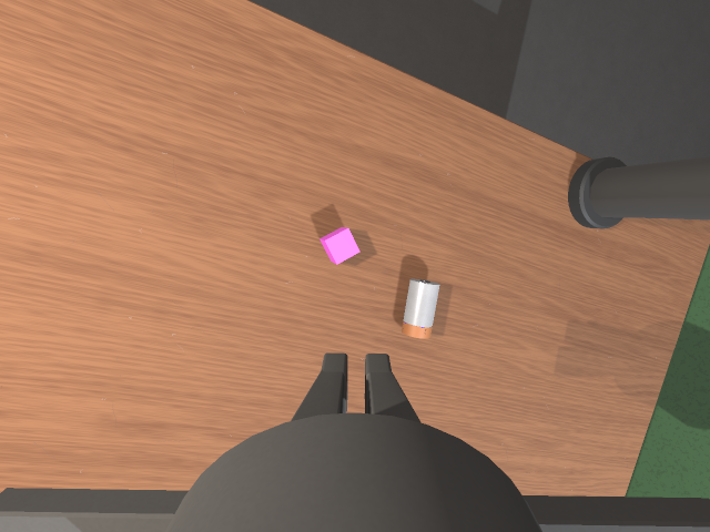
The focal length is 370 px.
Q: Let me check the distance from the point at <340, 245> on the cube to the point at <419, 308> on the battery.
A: 113 millimeters
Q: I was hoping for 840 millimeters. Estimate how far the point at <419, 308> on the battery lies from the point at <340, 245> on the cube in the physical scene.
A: 113 millimeters
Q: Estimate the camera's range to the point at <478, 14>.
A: 1123 millimeters
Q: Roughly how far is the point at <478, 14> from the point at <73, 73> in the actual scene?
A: 1188 millimeters
